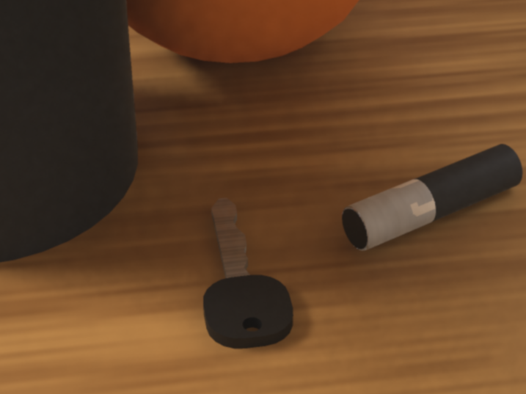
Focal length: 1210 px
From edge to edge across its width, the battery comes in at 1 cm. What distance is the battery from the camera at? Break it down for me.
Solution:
Actual size ~ 1.0 cm (as stated)
Edges: (423, 176), (441, 217)
Size in pixels = sqrt((441 - 423)**2 + (217 - 176)**2) = 45 px
Distance = focal length * actual size / size in pixels = 1210 * 1.0 / 45 = 26.9 cm
